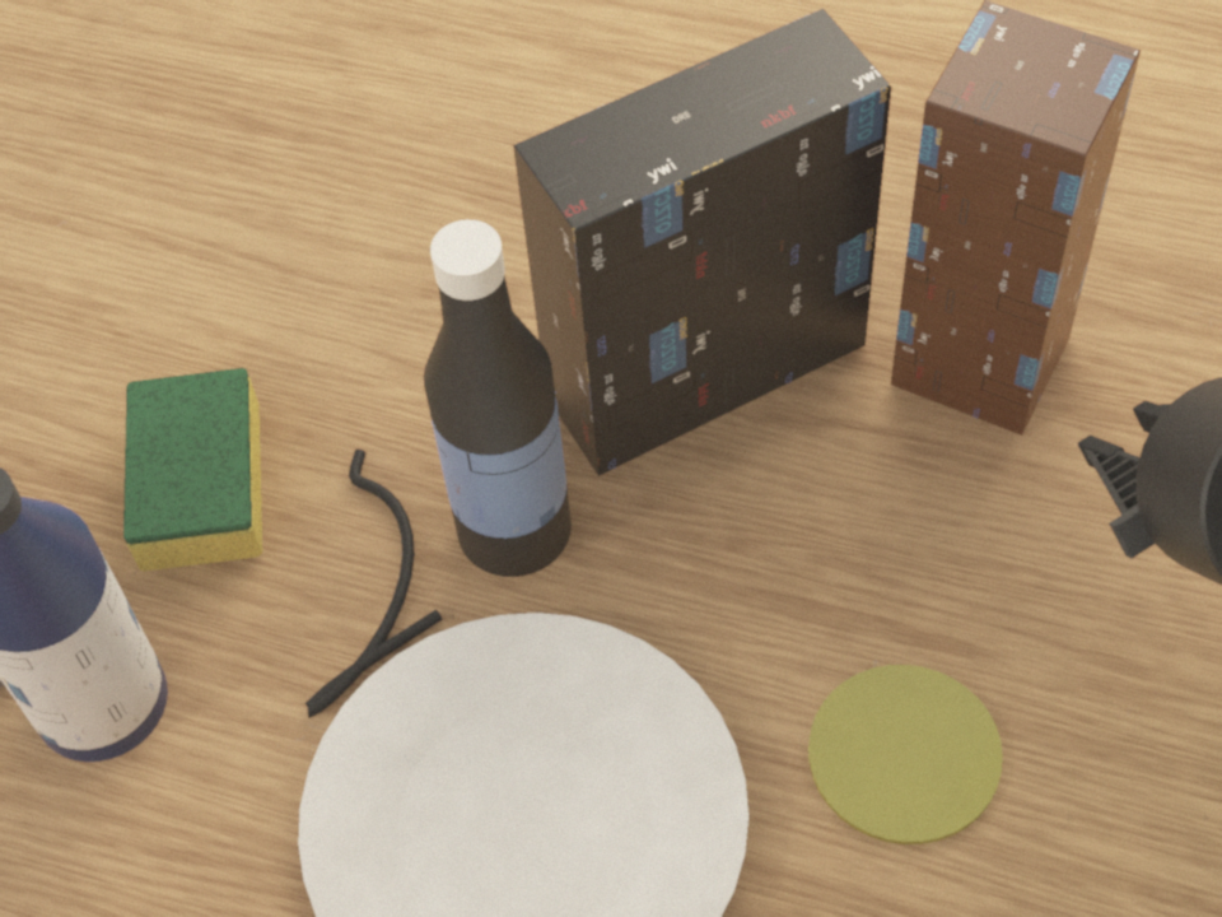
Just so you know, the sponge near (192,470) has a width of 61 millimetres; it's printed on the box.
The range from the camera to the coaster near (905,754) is 841 millimetres.
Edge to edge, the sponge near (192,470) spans 61 millimetres.
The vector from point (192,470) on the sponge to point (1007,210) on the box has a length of 382 millimetres.
